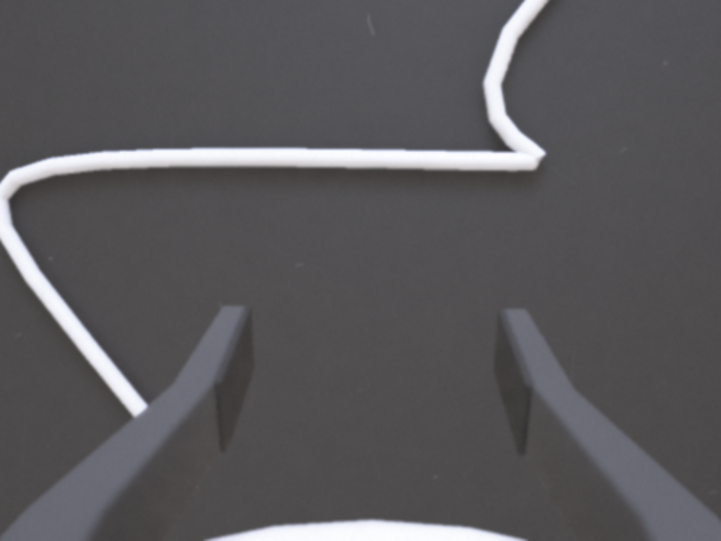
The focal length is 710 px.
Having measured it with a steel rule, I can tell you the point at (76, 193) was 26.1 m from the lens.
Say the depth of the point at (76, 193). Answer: About 26.1 centimeters, going by the photo. Is 26.1 m a typo?
